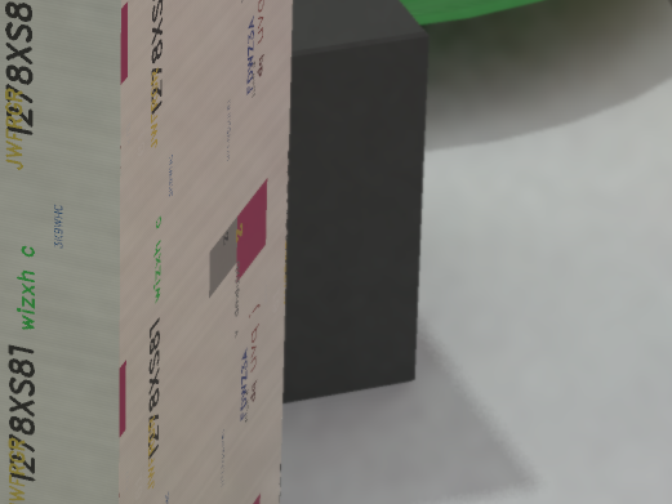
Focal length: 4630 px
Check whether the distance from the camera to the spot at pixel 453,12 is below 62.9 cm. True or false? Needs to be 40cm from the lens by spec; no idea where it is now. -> False.
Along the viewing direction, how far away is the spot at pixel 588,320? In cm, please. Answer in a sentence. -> The depth is 78.8 cm.
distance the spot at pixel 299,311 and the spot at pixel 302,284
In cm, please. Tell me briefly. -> Around 0.5 cm, point to point.
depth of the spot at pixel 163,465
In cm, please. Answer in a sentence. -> The depth is 64.4 cm.
